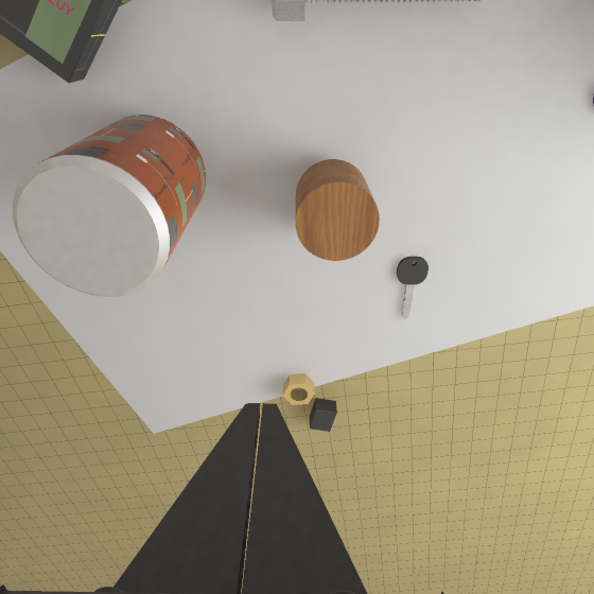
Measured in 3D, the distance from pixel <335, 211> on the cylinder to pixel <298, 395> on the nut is 20 cm.
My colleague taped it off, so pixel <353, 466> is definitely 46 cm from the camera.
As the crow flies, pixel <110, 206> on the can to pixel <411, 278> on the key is 22 cm.
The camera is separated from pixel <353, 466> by 46 cm.
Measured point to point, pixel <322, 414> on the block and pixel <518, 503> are 28 cm apart.
